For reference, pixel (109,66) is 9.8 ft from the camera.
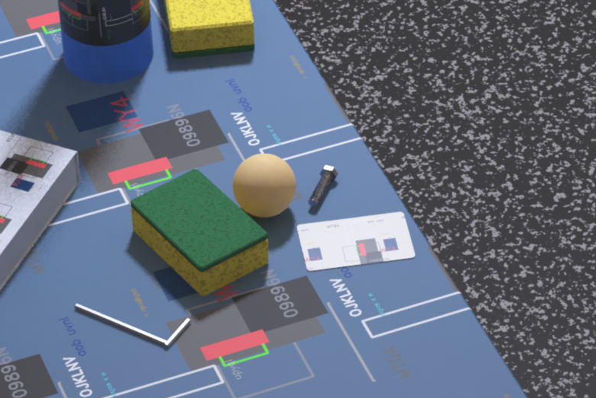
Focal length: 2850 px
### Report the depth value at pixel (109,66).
Relative to the camera, pixel (109,66) sits at a depth of 9.8 ft.

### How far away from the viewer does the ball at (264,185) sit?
In camera coordinates, the ball at (264,185) has a depth of 9.2 ft.

